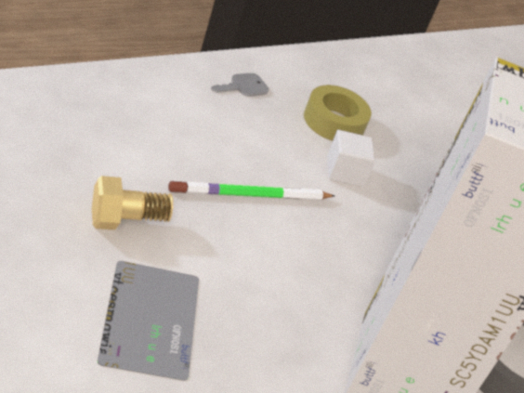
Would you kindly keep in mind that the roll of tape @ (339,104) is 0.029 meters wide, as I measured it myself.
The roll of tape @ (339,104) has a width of 0.029 meters.
